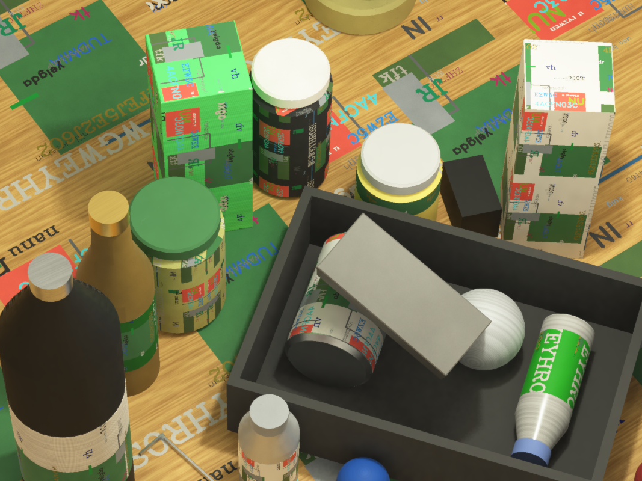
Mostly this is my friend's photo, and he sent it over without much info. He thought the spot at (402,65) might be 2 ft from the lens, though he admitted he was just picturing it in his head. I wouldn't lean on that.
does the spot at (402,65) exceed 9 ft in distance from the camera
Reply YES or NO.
NO
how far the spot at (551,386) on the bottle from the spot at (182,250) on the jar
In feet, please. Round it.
1 ft
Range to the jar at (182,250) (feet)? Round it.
6 ft
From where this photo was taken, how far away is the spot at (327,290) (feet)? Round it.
6 ft
